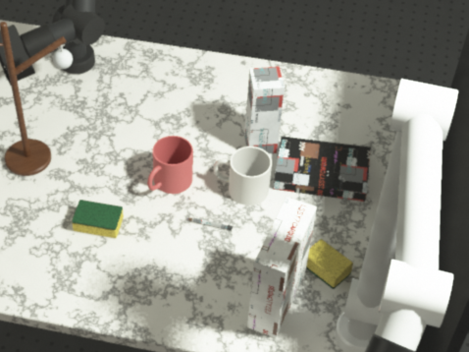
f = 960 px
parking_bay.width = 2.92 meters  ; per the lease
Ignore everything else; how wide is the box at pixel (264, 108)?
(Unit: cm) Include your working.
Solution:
Depth ≈ 202.1 cm
Opposite edges: (246, 108), (280, 110)
Size in the image = sqrt((280 - 246)^2 + (110 - 108)^2) = 34 px
Real size = depth * size in the image / focal length = 202.1 * 34 / 960 = 7.2 cm
